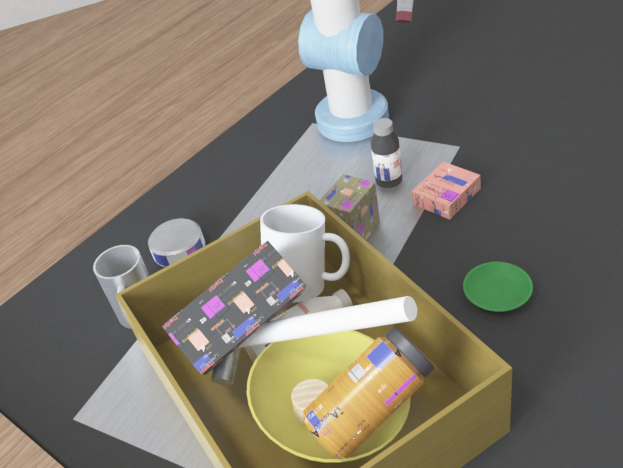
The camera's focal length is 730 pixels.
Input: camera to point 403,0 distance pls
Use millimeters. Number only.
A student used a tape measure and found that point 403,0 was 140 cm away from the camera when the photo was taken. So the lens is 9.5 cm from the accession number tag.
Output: 1400
